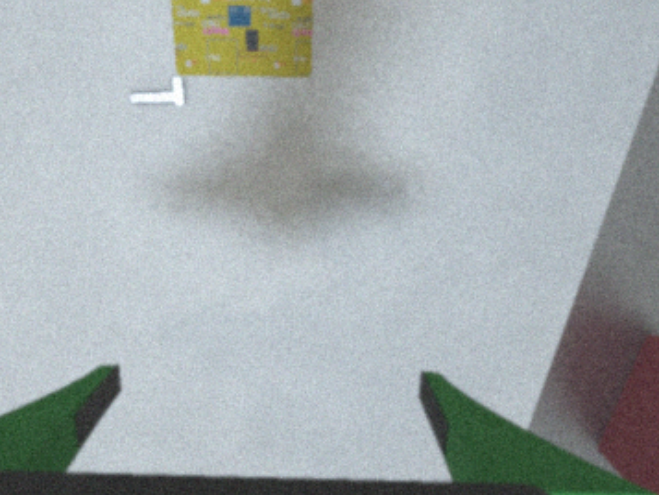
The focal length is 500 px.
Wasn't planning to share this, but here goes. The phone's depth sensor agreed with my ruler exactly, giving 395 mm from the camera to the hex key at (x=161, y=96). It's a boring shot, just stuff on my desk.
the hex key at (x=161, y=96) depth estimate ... 395 mm
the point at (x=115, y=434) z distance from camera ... 504 mm
